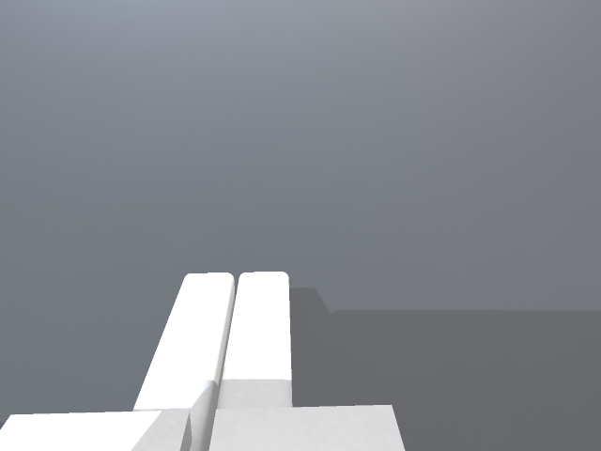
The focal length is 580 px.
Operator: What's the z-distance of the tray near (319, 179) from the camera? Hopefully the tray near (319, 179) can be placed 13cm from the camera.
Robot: 12.7cm
